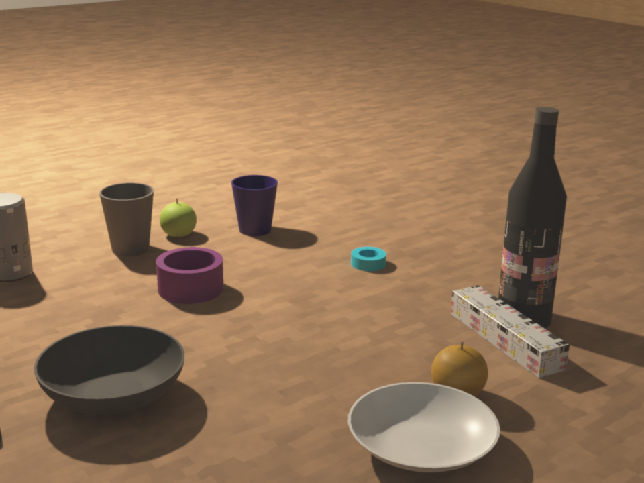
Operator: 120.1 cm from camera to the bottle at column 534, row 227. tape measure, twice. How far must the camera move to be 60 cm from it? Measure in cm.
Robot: 60.1 cm
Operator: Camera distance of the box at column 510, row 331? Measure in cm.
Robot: 117.7 cm
